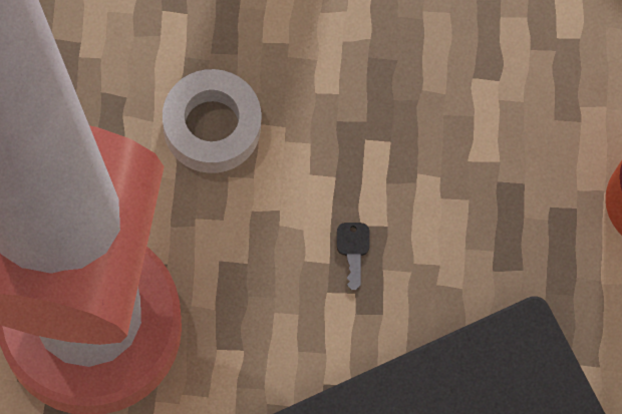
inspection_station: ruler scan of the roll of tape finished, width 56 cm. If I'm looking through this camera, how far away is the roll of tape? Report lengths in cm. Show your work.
56 cm can't be right, so I'll go by the picture.
Physical span ≈ 5.6 cm
Opposite edges: (163, 121), (260, 121)
Span in the image = 260 − 163 = 97 px
Focal length ≈ 1820 px
Distance = focal length × physical span ÷ span in the image = 1820 × 5.6 ÷ 97 = 105.1 cm
